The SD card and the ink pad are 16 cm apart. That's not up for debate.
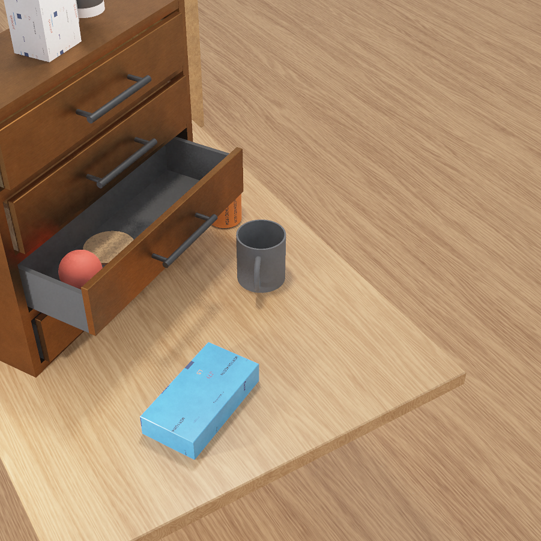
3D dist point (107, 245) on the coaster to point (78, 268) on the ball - 14 cm
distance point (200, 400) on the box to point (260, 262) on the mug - 30 cm
